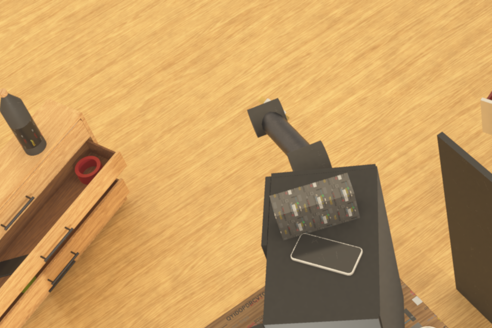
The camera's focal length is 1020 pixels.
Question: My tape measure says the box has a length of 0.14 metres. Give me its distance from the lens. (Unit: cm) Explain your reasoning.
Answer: Actual size: about 14.0 cm (as stated)
Opposite edges: (275, 218), (354, 195)
Apparent size = sqrt((354 - 275)^2 + (218 - 195)^2) = 82 px
Depth = focal length * actual size / apparent size = 1020 * 14.0 / 82 = 174.1 cm
